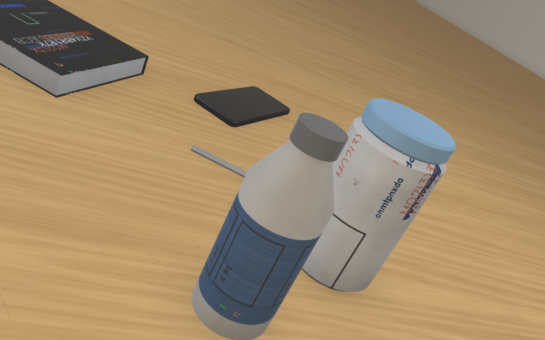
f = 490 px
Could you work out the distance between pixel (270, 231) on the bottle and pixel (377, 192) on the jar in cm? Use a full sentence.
From pixel (270, 231) on the bottle to pixel (377, 192) on the jar it is 10.9 centimetres.

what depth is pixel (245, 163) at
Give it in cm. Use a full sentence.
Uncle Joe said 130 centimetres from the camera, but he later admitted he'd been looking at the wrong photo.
The distance between the lens and pixel (245, 163) is 51.7 centimetres.

